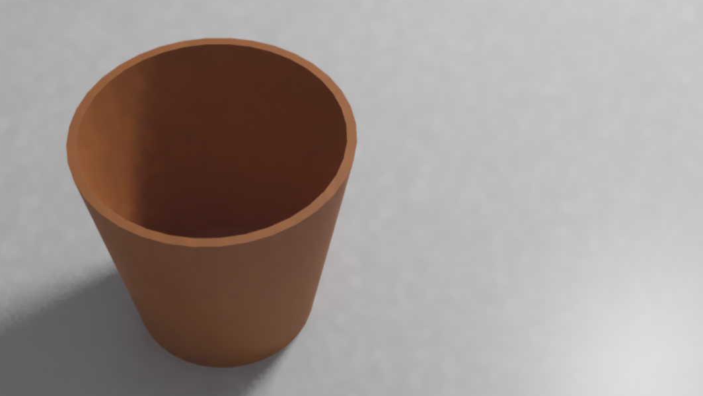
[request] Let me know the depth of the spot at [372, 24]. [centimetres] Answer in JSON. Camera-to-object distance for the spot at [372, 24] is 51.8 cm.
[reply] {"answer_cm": 51.8}
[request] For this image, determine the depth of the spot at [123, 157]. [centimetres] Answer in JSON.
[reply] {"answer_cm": 39.3}
